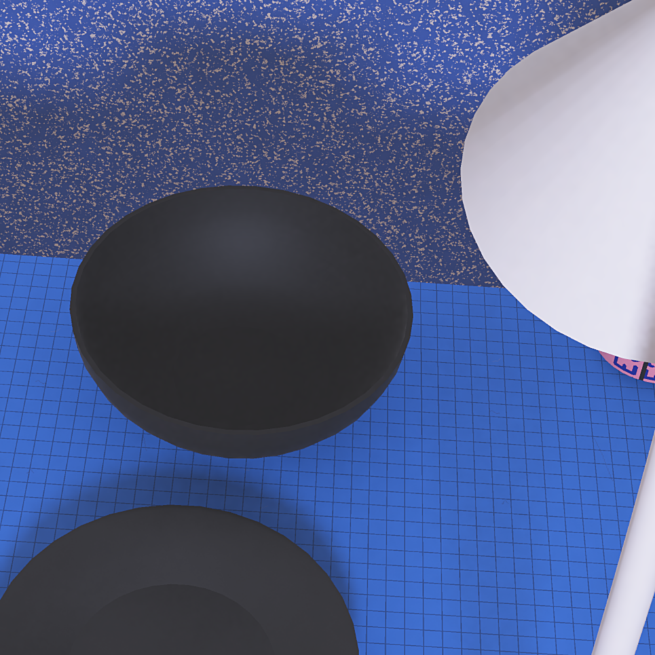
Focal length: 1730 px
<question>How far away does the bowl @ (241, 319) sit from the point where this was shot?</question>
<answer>1003 mm</answer>
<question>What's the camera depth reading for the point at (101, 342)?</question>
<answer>951 mm</answer>
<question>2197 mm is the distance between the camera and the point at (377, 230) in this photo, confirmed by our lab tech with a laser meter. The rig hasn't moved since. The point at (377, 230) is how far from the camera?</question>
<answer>2197 mm</answer>
